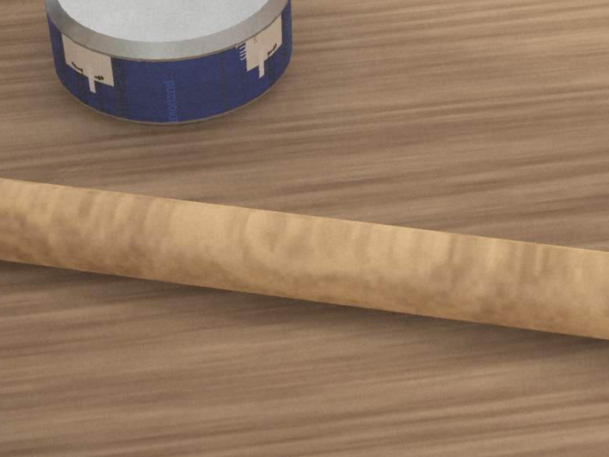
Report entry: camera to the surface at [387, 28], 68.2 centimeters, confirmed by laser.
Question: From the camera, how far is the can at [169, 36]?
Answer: Approximately 60.7 centimeters

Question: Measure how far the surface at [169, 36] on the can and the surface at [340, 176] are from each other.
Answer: Approximately 8.7 centimeters

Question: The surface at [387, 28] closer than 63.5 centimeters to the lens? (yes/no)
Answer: No

